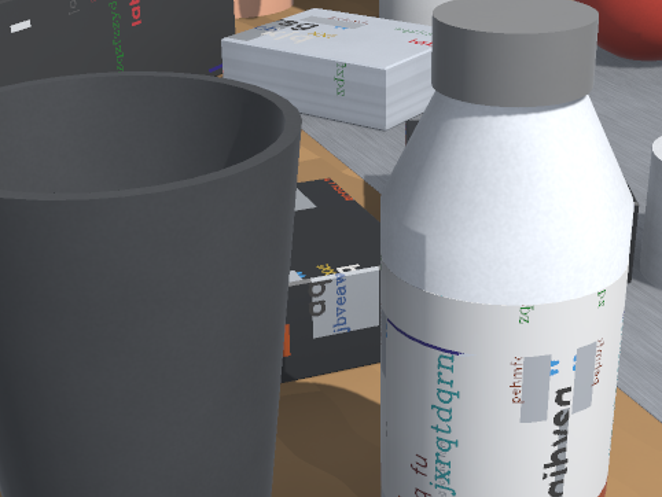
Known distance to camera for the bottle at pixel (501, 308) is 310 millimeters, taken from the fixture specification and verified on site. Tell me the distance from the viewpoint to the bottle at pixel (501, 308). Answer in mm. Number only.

310

